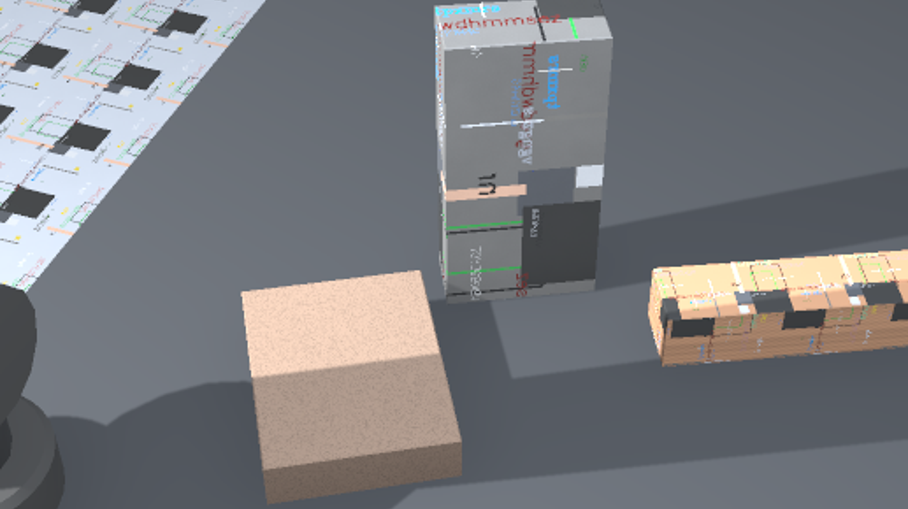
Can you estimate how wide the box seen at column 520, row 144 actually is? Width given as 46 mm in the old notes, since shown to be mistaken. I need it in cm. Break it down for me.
Distance ≈ 83.7 cm
Edges: (439, 150), (604, 147)
Apparent size = √((604 - 439)² + (150 - 147)²) = 165 px
Focal length ≈ 1590 px
Real size = distance × apparent size / focal length = 83.7 × 165 / 1590 = 8.7 cm
